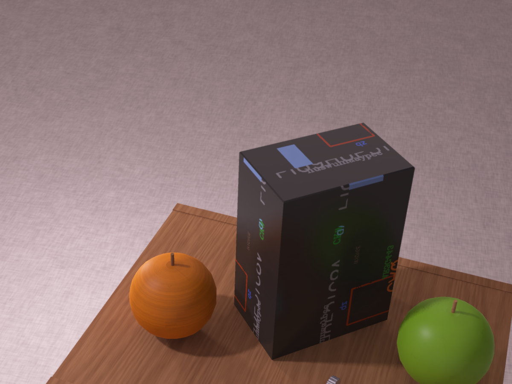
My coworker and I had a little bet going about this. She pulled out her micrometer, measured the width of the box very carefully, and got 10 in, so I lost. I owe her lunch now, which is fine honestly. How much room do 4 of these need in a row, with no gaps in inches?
That would be 40 in.
